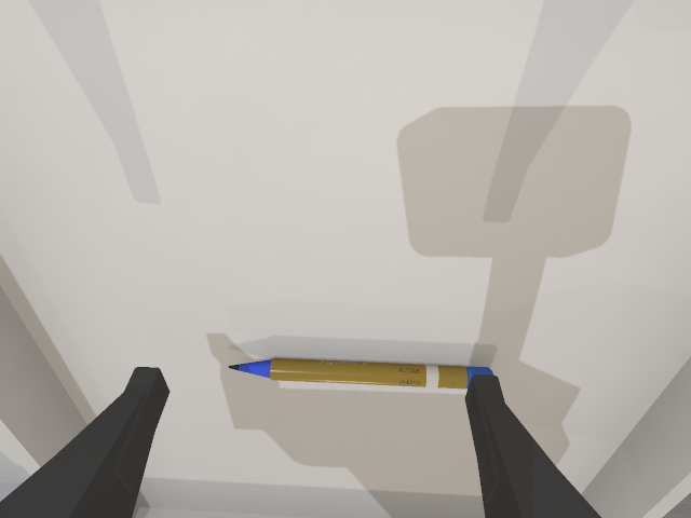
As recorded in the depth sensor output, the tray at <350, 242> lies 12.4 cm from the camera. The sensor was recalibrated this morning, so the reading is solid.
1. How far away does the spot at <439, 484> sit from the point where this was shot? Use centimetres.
21.1
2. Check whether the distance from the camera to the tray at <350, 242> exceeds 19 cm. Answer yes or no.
No
